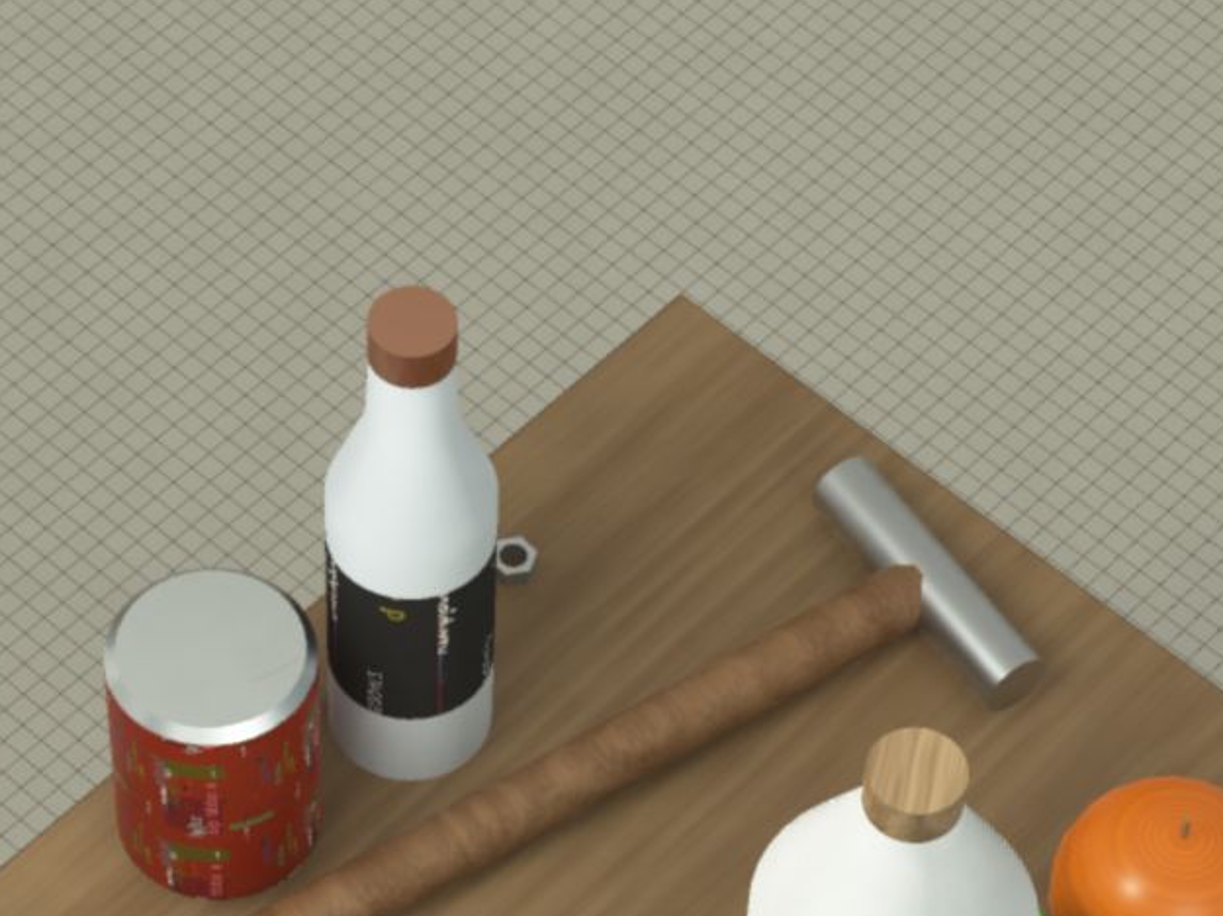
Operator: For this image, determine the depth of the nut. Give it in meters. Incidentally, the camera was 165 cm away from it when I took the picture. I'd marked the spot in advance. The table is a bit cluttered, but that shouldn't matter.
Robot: 1.65
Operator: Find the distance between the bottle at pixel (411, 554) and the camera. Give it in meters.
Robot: 1.5
